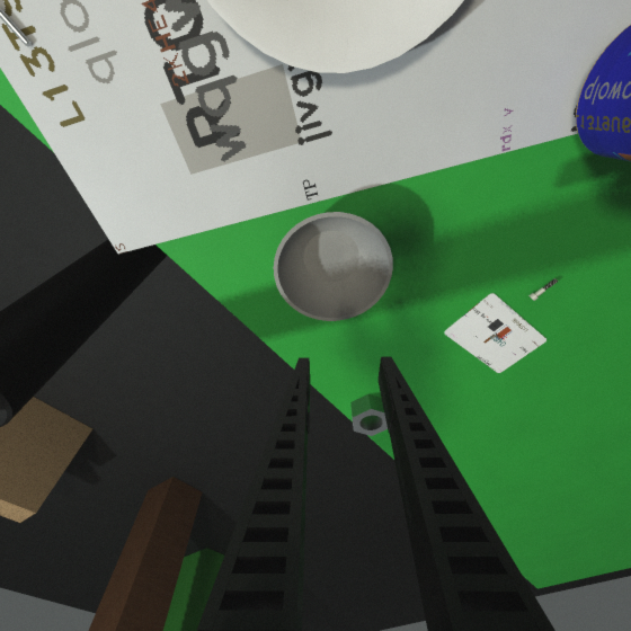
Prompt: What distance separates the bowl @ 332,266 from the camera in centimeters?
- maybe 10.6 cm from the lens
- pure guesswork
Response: 25.6 cm from the camera.

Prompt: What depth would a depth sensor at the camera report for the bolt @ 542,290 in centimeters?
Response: 26.9 cm from the camera.

